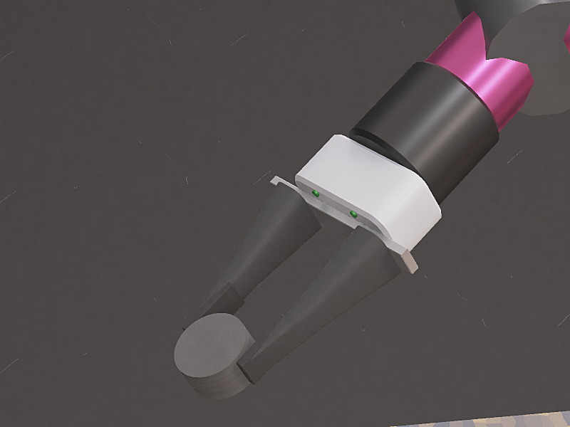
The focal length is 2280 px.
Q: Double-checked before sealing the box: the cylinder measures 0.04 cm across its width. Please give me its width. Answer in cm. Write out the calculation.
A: 0.04 cm can't be right, so I'll go by the picture.
Distance: about 129.9 cm
Edges: (186, 379), (248, 333)
Apparent size = sqrt((248 - 186)^2 + (379 - 333)^2) = 77 px
Physical size = distance * apparent size / focal length = 129.9 * 77 / 2280 = 4.4 cm
